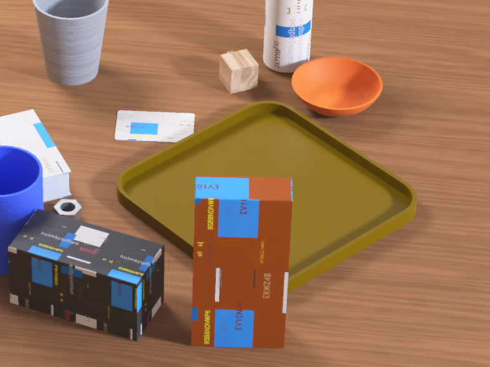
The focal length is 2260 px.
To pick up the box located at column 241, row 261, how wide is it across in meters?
0.09 metres.
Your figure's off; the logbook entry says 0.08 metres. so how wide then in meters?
0.08 metres.
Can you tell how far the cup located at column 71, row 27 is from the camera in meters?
2.21 metres.
